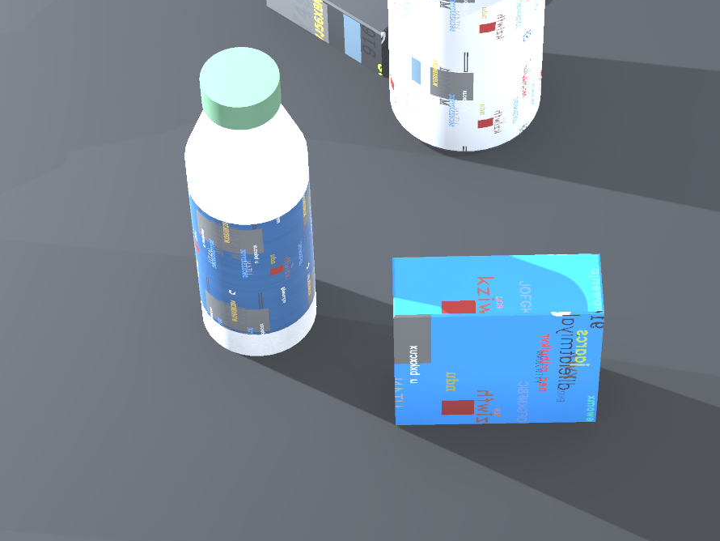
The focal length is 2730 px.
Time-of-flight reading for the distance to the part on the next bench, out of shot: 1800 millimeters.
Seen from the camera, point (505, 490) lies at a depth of 1078 millimeters.
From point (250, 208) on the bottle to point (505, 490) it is 152 millimeters.
